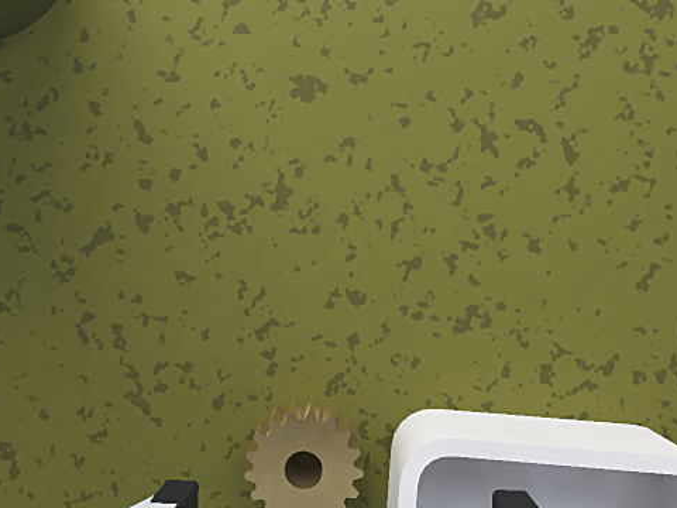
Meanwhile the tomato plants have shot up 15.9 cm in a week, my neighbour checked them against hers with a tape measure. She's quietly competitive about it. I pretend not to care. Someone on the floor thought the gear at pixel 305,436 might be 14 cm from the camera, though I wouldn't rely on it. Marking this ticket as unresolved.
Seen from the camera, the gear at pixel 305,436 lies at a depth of 17.5 cm.
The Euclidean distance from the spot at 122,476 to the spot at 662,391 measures 18.1 cm.
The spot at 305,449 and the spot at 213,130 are 10.7 cm apart.
